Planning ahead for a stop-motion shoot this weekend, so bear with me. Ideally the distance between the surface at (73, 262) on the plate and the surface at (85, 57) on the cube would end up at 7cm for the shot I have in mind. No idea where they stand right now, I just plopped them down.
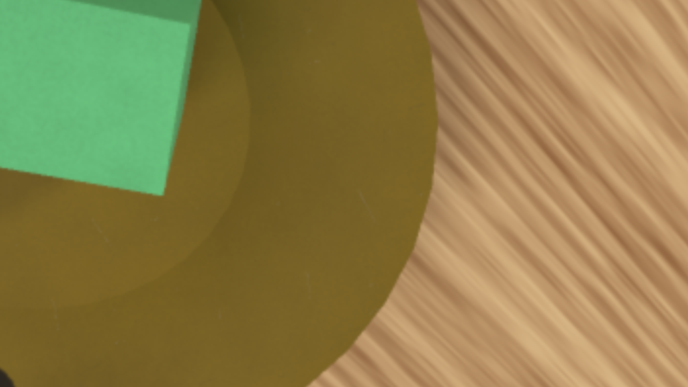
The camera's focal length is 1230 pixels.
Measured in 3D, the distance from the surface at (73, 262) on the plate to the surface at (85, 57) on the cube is 7.2cm.
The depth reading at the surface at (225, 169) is 25cm.
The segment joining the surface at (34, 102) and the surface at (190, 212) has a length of 5.7cm.
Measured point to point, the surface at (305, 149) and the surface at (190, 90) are 2.5cm apart.
